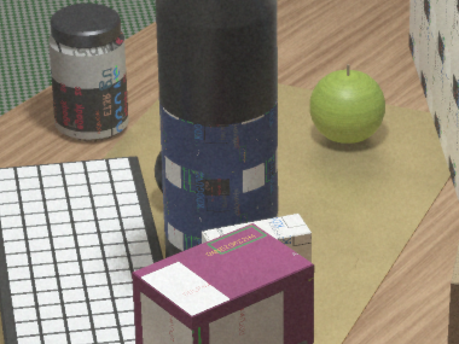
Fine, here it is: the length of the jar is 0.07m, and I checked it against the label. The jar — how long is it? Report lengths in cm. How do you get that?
Physical size = 7.0 cm (as stated)
No estimate is needed, so the answer is 7.0 cm.
